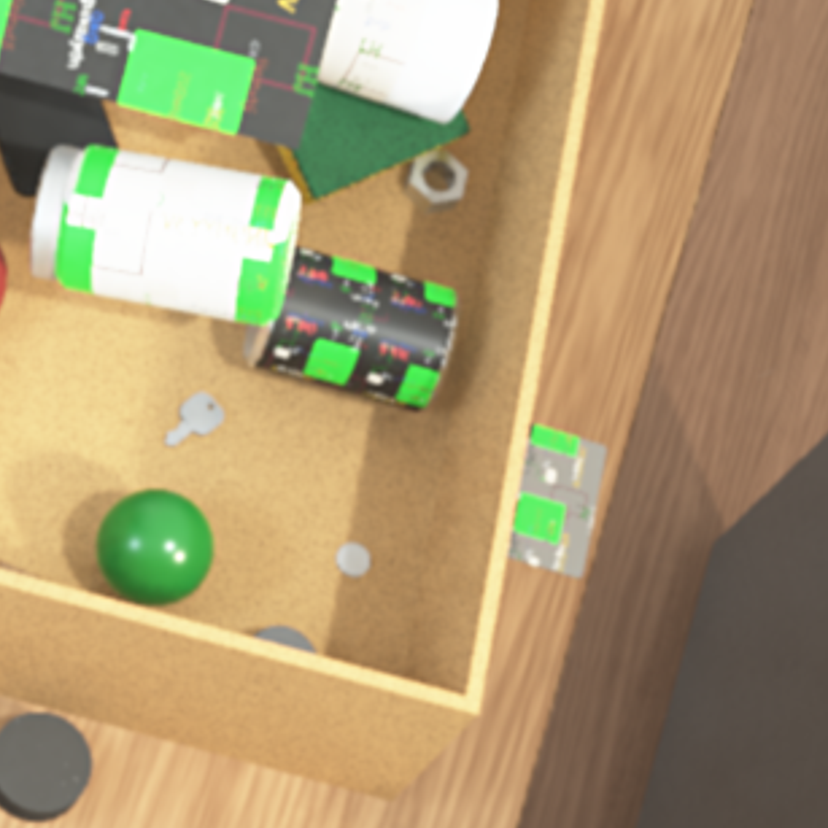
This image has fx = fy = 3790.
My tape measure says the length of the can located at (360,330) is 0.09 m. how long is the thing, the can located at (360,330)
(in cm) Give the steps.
Real span = 9.0 cm (from the question)
There's nothing to calculate: the length is 9.0 cm.
